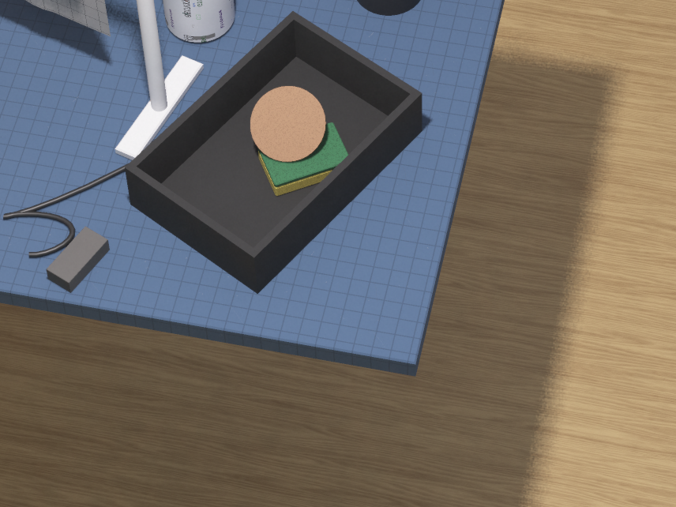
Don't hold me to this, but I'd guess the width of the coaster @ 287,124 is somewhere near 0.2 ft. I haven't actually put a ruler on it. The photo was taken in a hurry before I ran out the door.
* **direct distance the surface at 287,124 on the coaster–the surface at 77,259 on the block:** 1 ft
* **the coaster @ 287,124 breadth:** 0.3 ft
